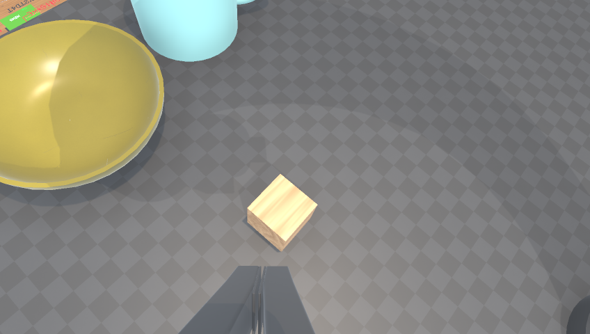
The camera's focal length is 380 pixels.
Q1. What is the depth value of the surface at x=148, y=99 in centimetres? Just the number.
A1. 29

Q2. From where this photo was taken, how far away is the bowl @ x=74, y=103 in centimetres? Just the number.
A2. 29.4

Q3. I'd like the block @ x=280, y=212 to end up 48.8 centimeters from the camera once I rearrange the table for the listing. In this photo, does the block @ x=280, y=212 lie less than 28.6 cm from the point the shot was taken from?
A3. Yes

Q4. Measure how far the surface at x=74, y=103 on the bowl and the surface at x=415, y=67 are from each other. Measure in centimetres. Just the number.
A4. 29.4

